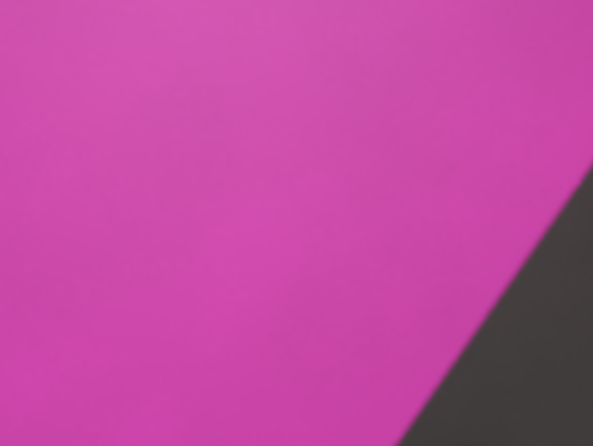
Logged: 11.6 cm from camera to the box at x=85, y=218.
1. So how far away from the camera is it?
11.6 cm
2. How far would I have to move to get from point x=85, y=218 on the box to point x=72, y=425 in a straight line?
2.3 cm
